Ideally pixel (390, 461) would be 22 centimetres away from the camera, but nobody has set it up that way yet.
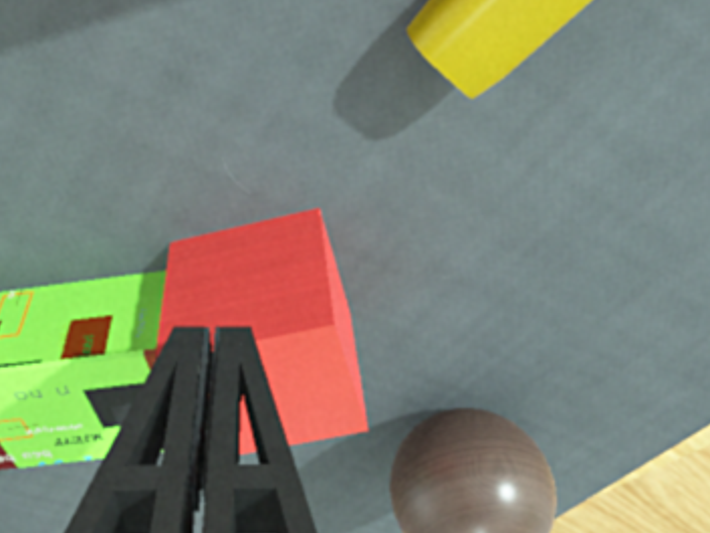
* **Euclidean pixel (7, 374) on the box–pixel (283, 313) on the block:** 5.9 centimetres
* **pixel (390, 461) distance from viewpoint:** 21.4 centimetres
